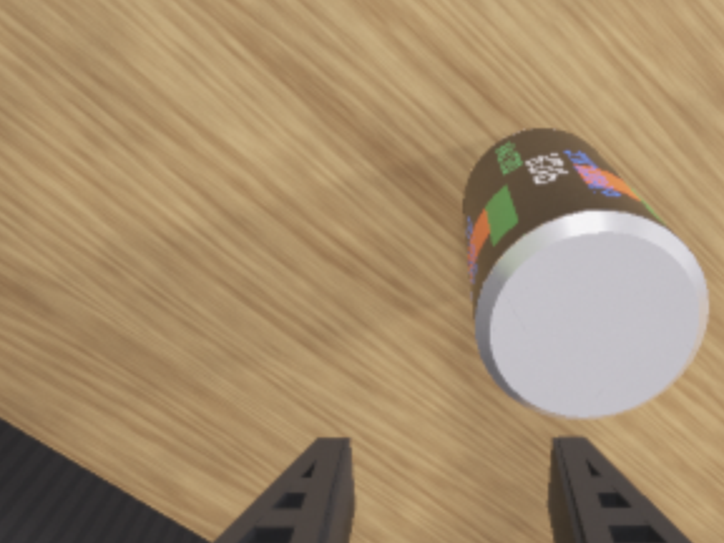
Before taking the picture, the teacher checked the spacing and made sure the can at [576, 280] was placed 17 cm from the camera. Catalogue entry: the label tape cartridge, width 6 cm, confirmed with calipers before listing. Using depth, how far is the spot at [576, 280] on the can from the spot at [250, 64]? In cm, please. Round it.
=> 17
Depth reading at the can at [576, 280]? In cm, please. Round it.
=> 17
